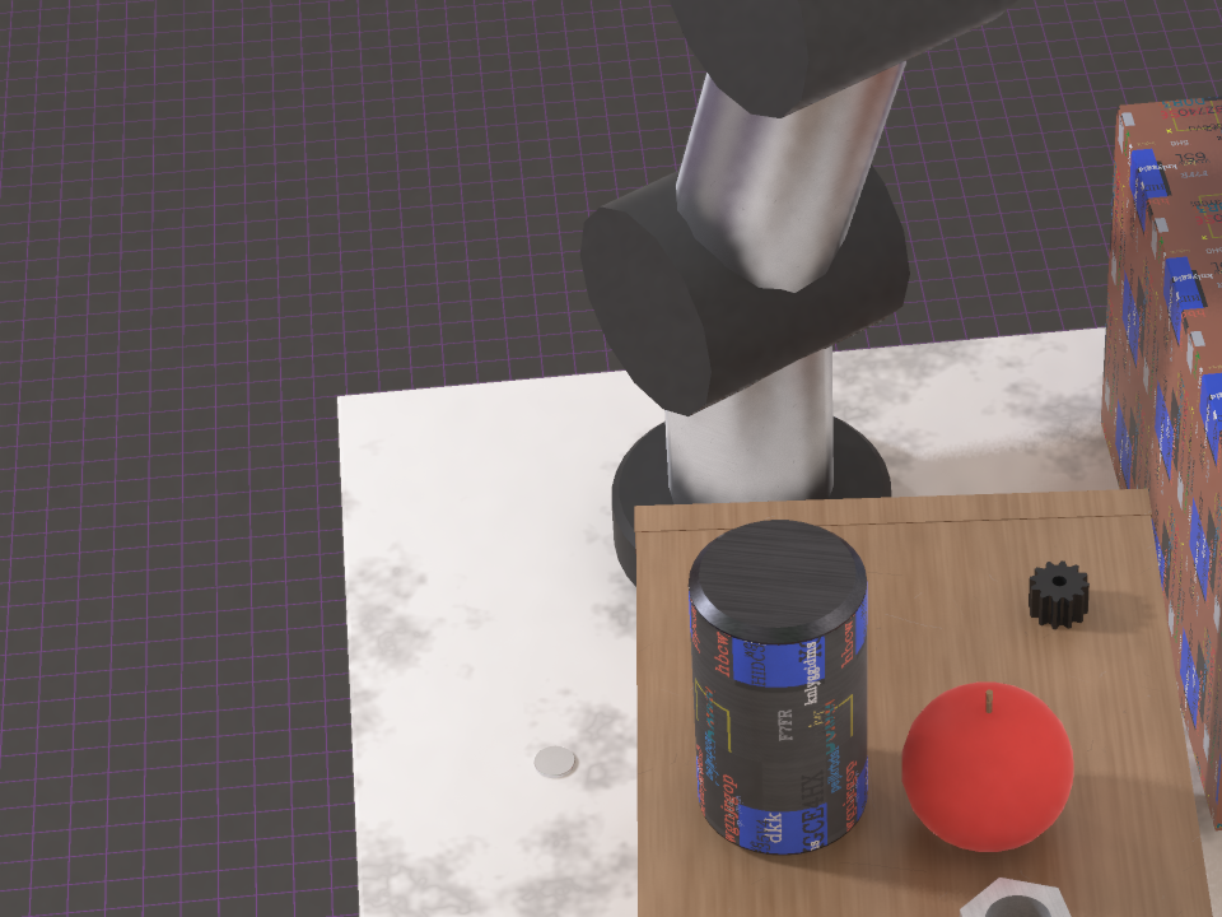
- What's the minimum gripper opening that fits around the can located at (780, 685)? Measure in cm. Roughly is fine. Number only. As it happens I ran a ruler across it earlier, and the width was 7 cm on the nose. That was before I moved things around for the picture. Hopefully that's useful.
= 7
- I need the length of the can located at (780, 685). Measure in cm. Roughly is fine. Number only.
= 14
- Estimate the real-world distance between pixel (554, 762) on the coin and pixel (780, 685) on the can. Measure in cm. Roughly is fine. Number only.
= 41
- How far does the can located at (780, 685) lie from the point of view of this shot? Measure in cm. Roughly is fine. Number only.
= 149
